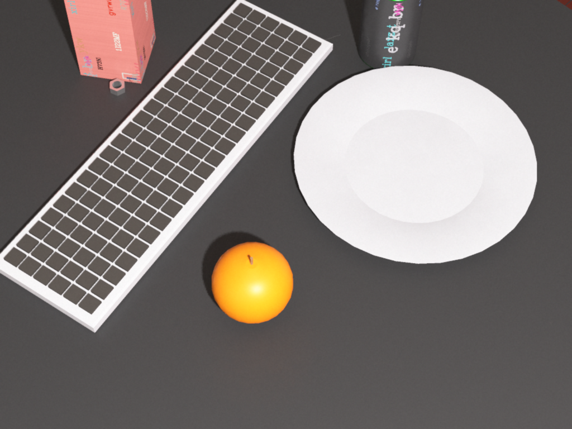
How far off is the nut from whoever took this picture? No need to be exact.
around 125 centimetres
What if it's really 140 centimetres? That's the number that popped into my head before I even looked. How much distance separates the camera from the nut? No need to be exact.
around 125 centimetres
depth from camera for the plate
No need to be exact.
around 119 centimetres
